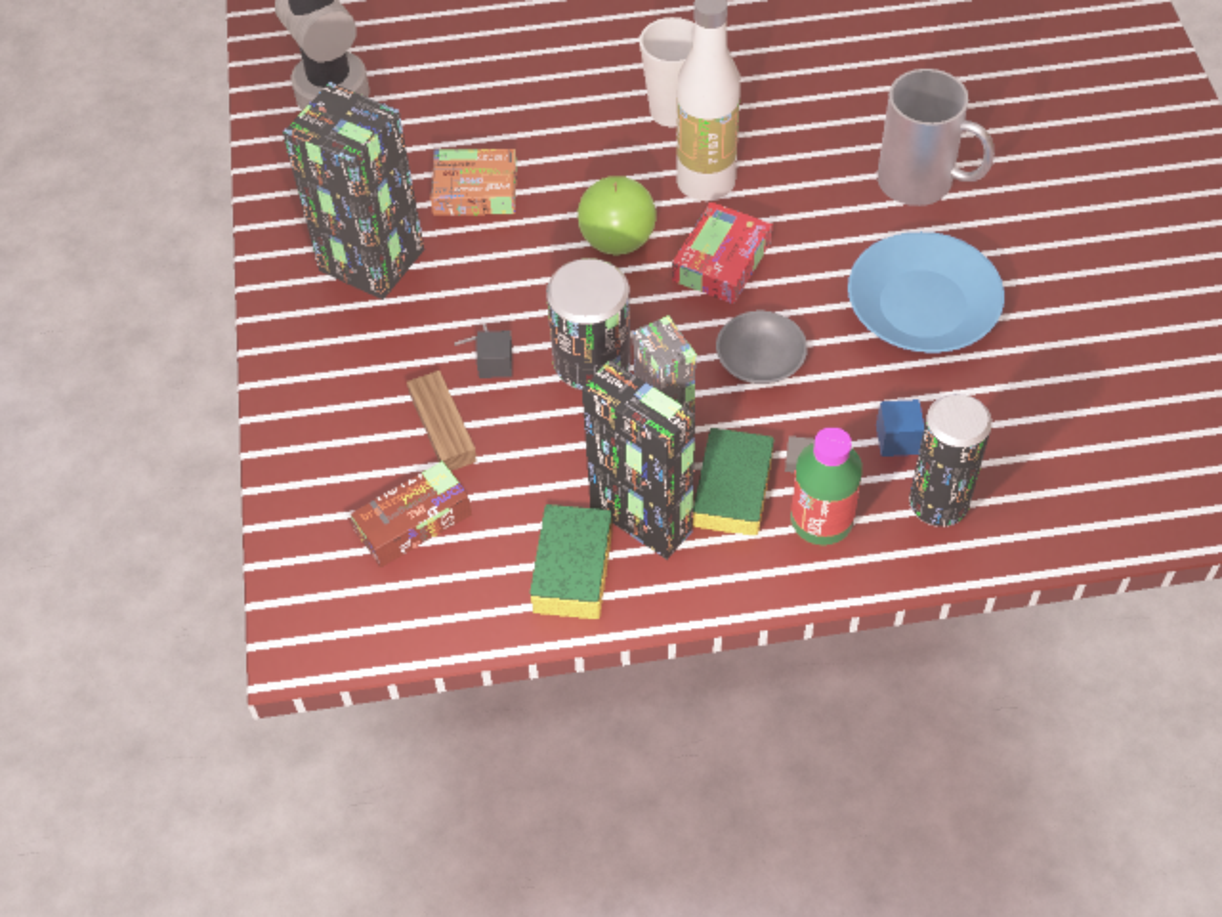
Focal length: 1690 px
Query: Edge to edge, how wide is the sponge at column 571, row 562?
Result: Looks like 6cm.
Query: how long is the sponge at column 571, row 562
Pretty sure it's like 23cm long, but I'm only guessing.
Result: I'd say 9cm.
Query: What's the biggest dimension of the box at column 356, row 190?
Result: 21cm end to end.
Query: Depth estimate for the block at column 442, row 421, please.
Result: Around 154cm.
